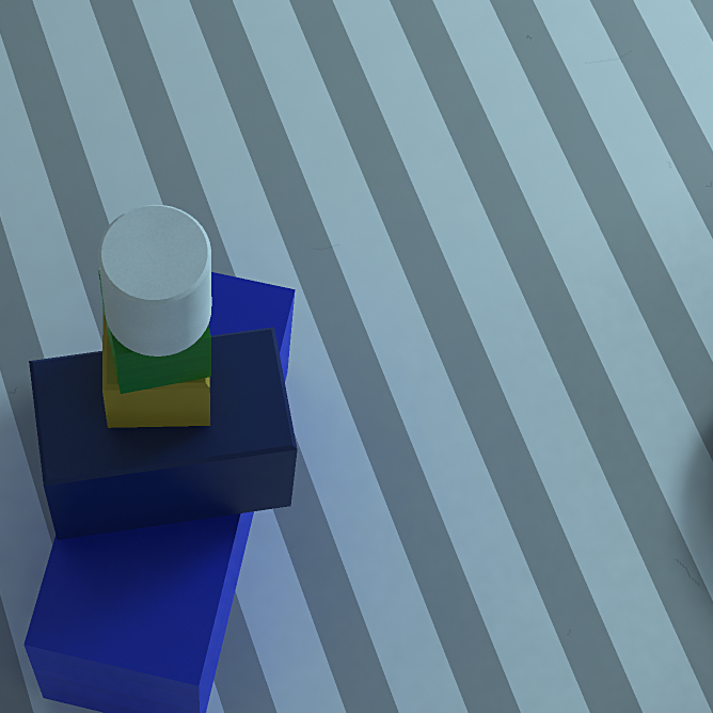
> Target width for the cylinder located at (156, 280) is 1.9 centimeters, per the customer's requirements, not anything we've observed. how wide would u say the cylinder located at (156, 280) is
3.1 centimeters
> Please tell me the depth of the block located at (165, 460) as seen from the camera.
58.7 centimeters
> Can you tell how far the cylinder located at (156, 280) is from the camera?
50.3 centimeters
